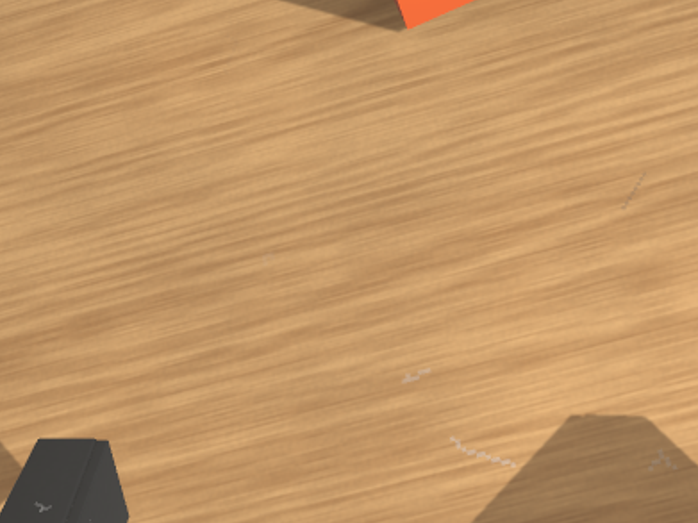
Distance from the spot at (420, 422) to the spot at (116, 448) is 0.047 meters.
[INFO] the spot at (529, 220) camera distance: 0.151 meters
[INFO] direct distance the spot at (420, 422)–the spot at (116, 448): 0.047 meters
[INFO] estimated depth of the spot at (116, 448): 0.155 meters
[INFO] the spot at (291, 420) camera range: 0.149 meters
